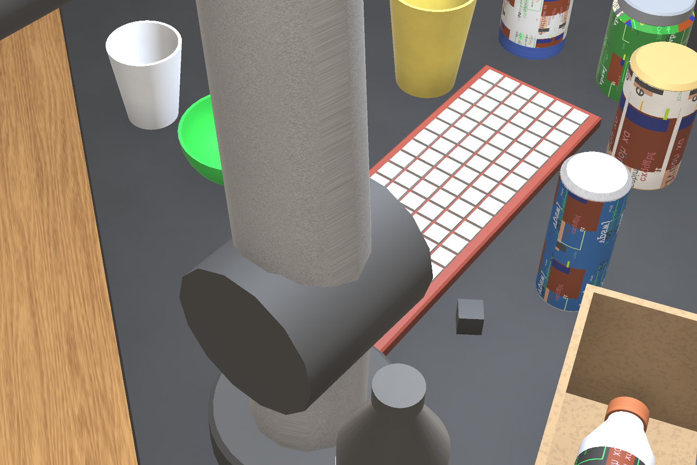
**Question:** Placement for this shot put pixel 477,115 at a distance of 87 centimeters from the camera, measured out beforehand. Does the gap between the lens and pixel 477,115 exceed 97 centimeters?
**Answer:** nope

